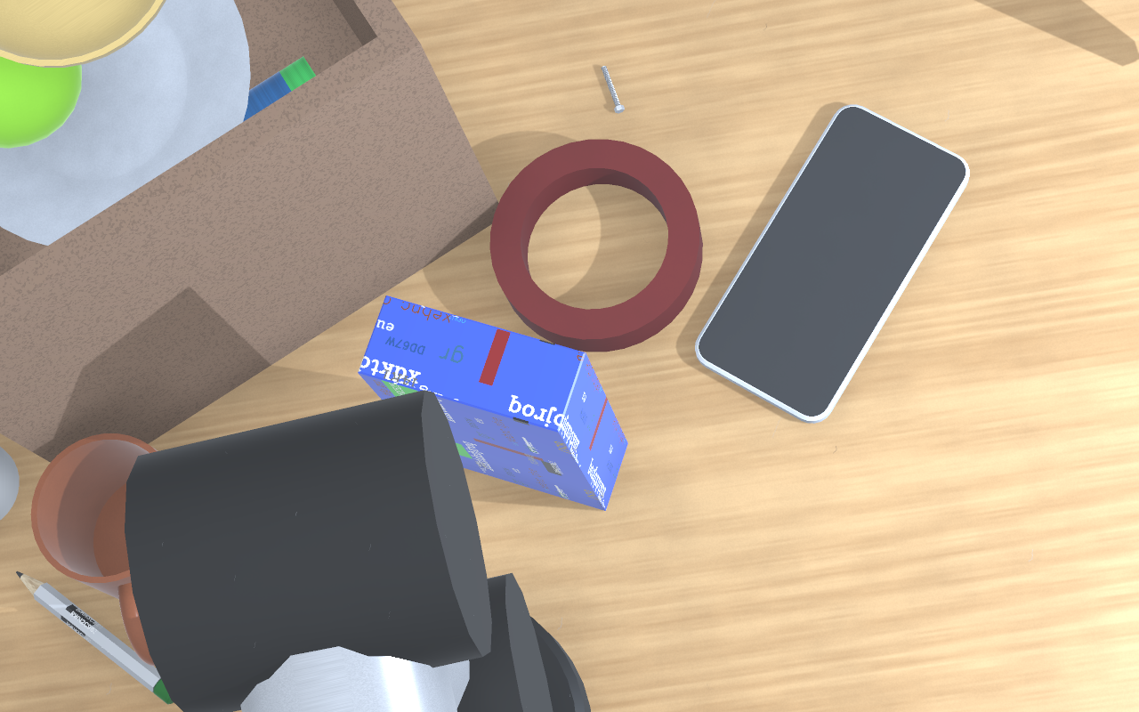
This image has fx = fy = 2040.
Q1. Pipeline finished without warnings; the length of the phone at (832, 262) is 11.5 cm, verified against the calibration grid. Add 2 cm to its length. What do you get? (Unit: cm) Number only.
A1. 13.5

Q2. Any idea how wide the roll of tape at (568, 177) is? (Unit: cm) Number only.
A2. 7.7

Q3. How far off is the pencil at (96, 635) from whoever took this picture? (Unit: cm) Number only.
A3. 74.6

